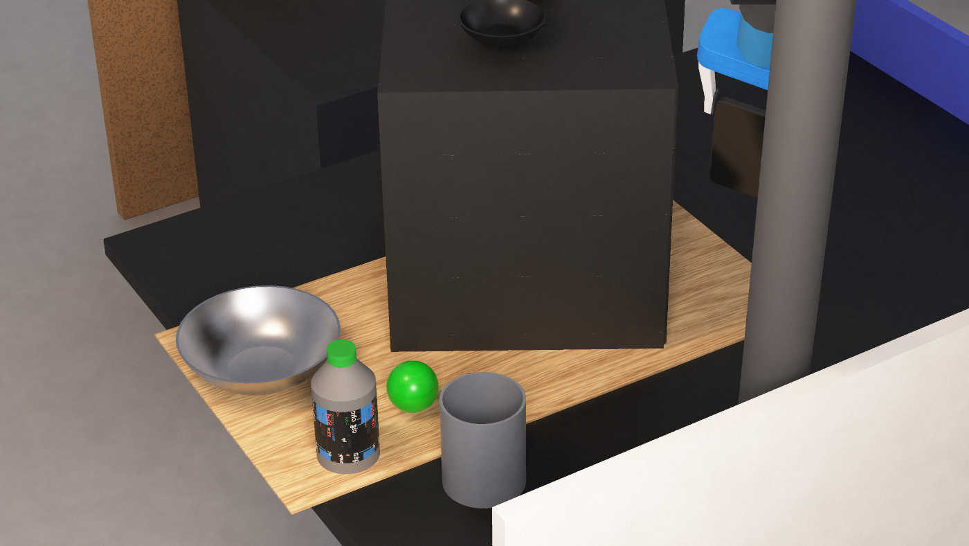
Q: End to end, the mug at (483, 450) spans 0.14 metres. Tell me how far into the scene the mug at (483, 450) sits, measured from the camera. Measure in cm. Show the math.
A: Physical size = 14.0 cm (as stated)
Opposite edges: (482, 372), (482, 508)
Apparent size = 508 - 372 = 136 px
Focal length ≈ 2020 px
Depth = focal length · physical size / apparent size = 2020 · 14.0 / 136 = 207.9 cm
